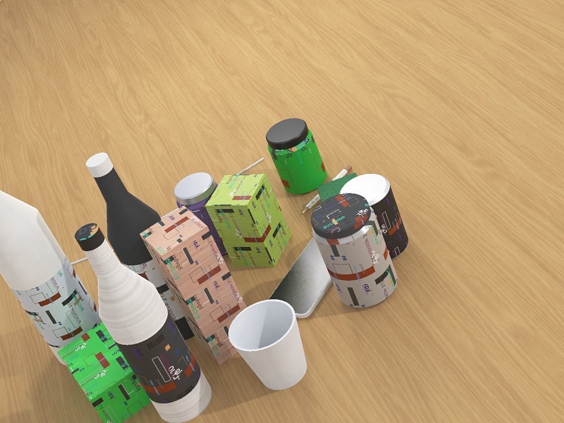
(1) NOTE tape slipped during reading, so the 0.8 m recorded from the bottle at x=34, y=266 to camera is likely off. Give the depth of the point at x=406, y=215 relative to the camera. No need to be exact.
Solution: The point at x=406, y=215 sits 1.5 m from the camera.
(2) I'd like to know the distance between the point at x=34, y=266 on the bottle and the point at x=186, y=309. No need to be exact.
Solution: Measured in 3D, the distance from the point at x=34, y=266 on the bottle to the point at x=186, y=309 is 0.2 m.
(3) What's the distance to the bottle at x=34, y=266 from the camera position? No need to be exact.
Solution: Relative to the camera, the bottle at x=34, y=266 sits at a depth of 1.4 m.
